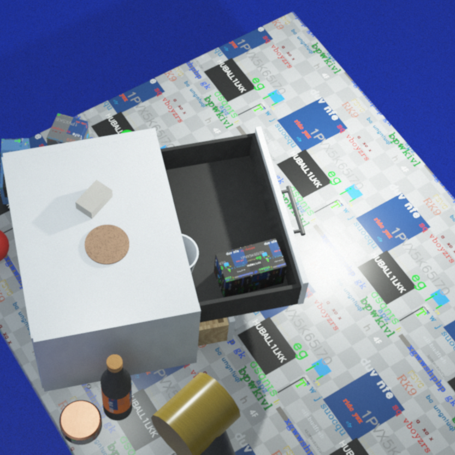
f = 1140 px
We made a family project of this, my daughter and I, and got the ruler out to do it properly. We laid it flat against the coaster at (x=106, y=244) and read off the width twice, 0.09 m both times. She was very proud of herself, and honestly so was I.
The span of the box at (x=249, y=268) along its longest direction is 0.14 m.
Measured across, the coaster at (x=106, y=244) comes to 0.09 m.
